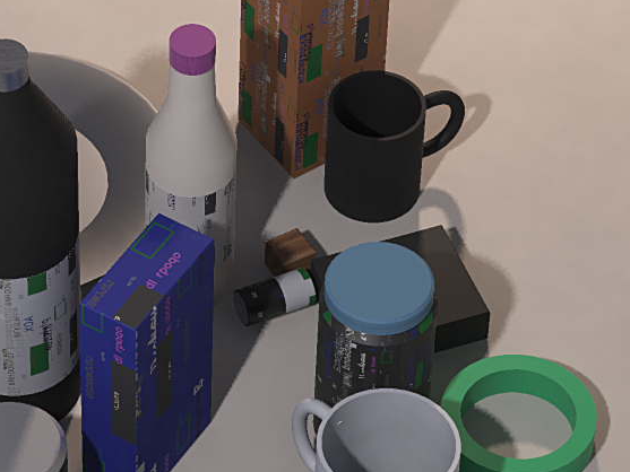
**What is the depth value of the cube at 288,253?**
Depth: 2.62 meters.

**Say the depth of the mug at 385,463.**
2.49 meters or so.

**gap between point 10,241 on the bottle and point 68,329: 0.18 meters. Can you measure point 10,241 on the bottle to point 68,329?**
The answer is 0.18 meters.

